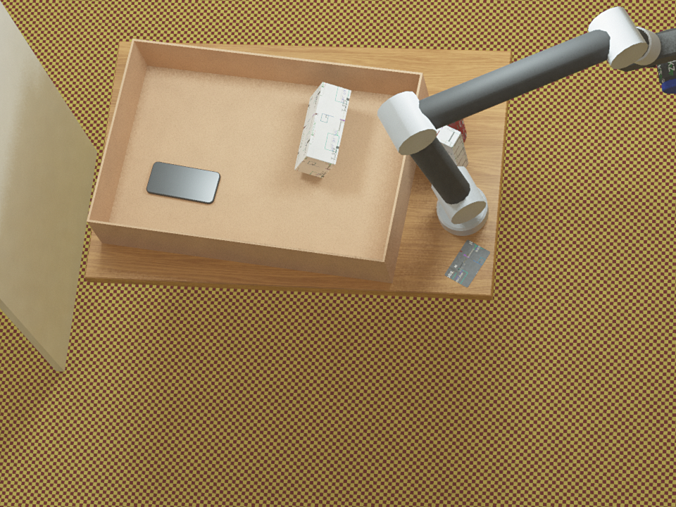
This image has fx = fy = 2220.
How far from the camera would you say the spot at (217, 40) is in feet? 17.4 ft from the camera.
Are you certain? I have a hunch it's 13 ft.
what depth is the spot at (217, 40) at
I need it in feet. I'd say 17.4 ft.
